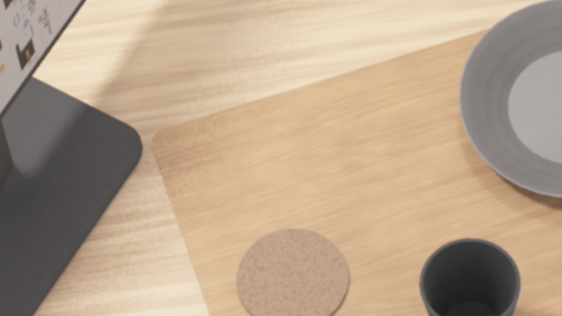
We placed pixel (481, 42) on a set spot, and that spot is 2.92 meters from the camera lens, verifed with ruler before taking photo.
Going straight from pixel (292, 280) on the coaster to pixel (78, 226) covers 0.19 meters.
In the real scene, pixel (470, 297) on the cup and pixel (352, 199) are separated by 0.14 meters, point to point.
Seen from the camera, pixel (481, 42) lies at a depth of 2.92 meters.
